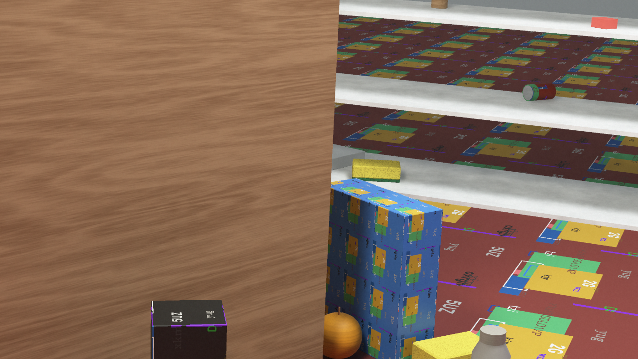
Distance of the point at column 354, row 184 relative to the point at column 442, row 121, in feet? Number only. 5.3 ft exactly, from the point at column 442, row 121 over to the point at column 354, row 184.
5.3

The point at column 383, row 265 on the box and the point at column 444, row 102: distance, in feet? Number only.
3.1

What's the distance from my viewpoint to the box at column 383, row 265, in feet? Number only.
5.1

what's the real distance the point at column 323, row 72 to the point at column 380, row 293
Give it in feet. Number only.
1.1

